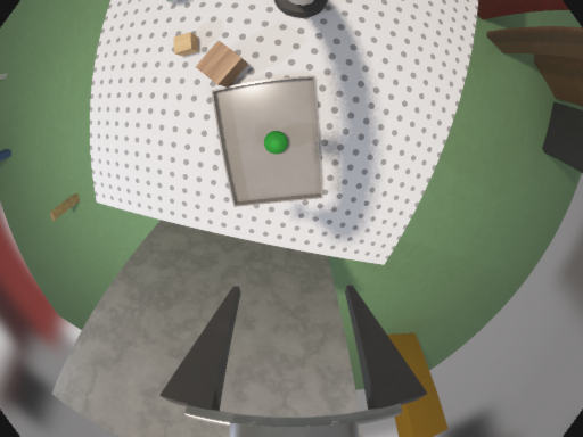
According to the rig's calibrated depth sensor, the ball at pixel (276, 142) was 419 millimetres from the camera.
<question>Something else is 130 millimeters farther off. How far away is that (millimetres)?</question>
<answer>549 millimeters</answer>
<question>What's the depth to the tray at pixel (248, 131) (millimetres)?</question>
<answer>452 millimeters</answer>
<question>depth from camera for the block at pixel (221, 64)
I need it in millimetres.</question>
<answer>317 millimeters</answer>
